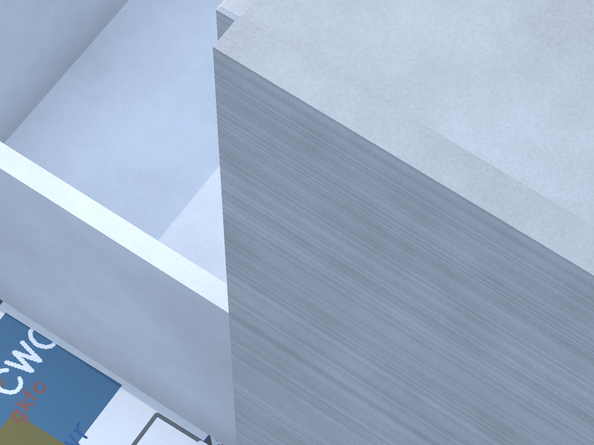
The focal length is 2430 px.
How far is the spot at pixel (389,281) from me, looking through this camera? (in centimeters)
62.9
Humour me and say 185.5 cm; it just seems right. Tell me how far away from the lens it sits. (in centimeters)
62.9
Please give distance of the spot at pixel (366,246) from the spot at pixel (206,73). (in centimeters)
33.4
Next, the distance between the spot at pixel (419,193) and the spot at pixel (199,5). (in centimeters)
39.4
